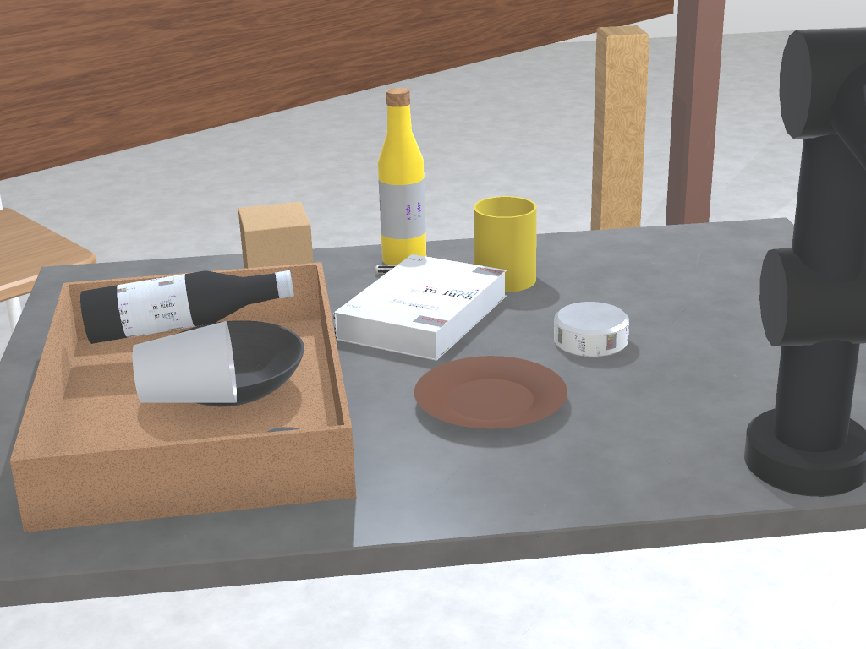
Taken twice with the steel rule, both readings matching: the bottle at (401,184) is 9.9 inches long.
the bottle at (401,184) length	9.9 inches
